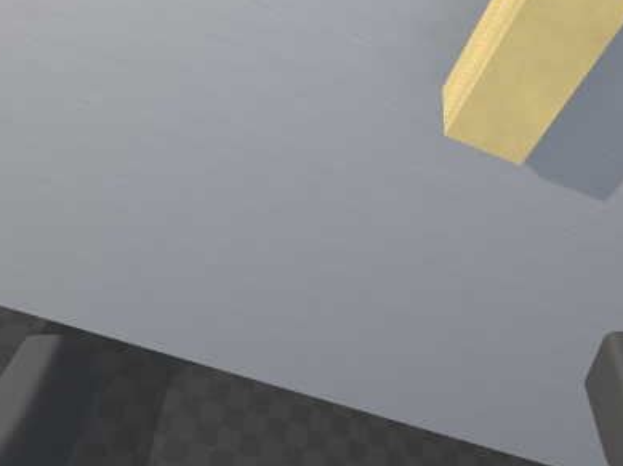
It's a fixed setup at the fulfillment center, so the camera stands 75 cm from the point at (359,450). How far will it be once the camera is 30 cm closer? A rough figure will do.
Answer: 45 cm
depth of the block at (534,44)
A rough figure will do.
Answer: 21 cm
